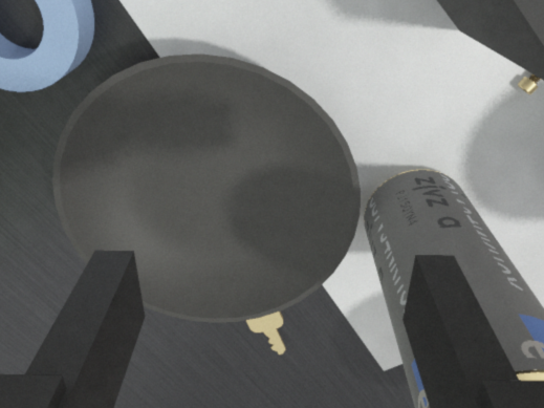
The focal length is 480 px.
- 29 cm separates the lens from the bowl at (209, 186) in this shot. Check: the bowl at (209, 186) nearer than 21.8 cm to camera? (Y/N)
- N.
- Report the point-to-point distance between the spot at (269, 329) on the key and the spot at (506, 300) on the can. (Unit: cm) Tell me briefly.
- 19.9 cm
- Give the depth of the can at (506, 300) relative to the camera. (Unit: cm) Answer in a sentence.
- The depth is 18.2 cm.
